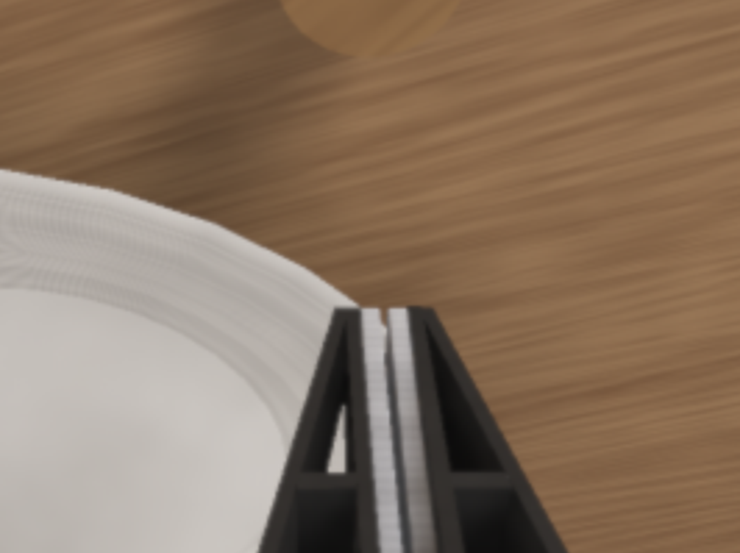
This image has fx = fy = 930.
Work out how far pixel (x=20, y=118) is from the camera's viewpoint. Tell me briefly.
Roughly 16.6 centimeters from the viewpoint.
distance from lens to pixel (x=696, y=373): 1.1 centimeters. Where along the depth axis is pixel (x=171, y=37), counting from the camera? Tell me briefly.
15.6 centimeters, roughly.
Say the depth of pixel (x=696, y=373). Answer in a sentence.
It looks closer to 22.2 centimeters, so I'd double-check that 1.1 centimeters.
